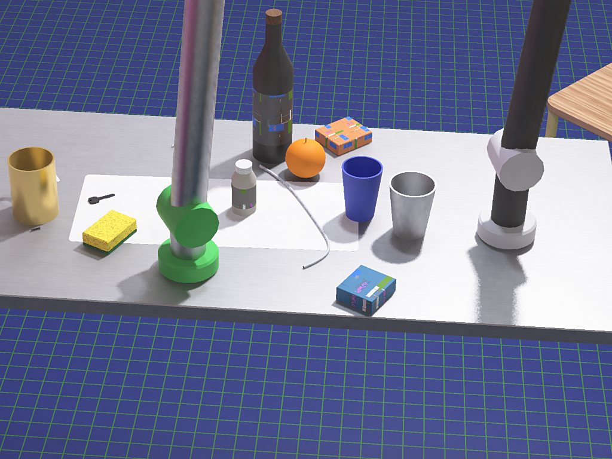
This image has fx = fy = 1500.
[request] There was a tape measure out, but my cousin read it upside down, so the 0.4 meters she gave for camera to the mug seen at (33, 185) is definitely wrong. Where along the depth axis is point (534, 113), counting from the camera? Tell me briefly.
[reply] Estimated at 2.51 meters.
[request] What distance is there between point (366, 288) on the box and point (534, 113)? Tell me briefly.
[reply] roughly 0.41 meters
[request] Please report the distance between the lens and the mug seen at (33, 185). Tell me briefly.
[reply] It's roughly 2.62 meters from the lens.
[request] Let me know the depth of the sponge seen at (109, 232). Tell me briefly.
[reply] About 2.61 meters from the camera.
